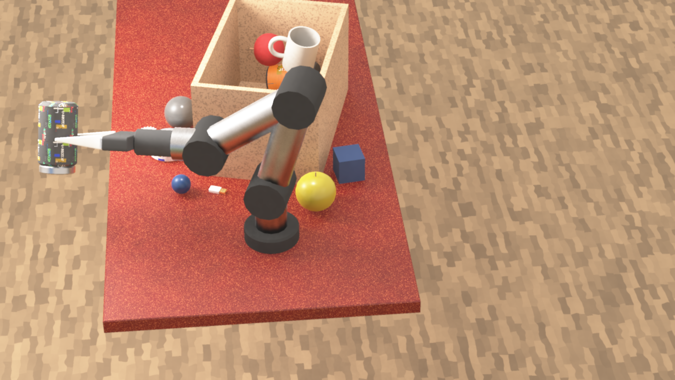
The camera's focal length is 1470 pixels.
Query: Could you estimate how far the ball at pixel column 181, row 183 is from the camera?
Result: Approx. 3.01 meters.
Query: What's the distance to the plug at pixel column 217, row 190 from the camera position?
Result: Approx. 3.03 meters.
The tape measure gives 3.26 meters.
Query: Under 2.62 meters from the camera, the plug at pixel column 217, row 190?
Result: No.
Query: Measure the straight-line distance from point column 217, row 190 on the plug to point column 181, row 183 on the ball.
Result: Approx. 0.08 meters.
